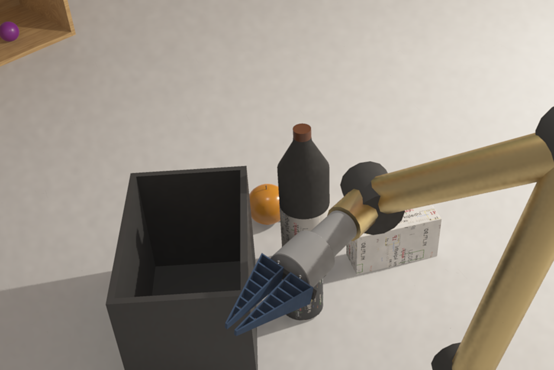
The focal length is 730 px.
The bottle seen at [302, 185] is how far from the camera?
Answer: 118.9cm
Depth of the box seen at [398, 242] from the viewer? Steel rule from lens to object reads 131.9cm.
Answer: 131.9cm
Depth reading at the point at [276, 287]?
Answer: 87.7cm
